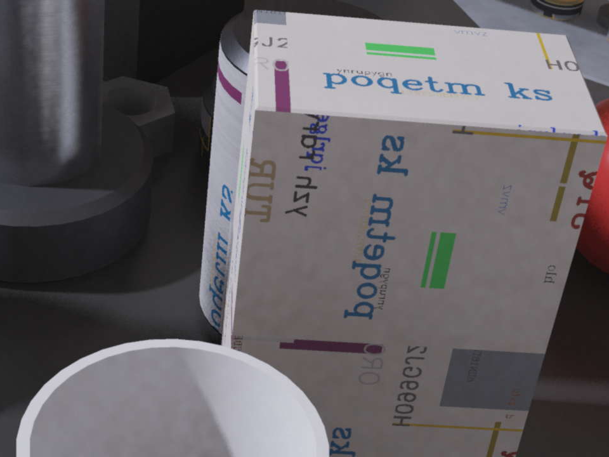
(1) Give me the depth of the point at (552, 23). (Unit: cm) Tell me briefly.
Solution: 213.3cm, roughly.
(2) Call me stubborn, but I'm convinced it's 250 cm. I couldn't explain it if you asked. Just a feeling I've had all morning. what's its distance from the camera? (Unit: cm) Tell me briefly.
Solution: It's roughly 213.3cm from the lens.
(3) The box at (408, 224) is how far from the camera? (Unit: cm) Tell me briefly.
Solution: Around 38cm.
